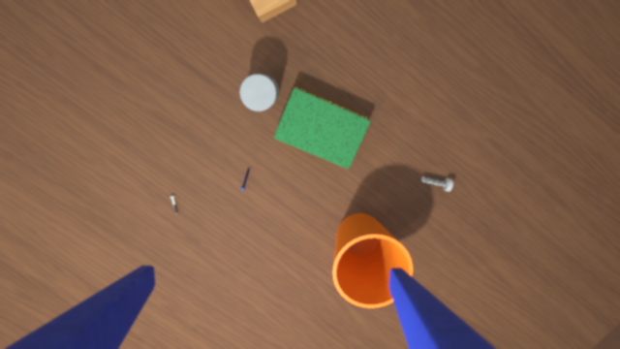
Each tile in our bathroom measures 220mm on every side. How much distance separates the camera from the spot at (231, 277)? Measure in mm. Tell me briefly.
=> Depth: 471mm.
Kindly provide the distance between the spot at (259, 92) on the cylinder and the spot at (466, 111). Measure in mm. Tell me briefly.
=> roughly 223mm
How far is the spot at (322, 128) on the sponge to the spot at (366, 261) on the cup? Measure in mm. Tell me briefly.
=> Just about 159mm.
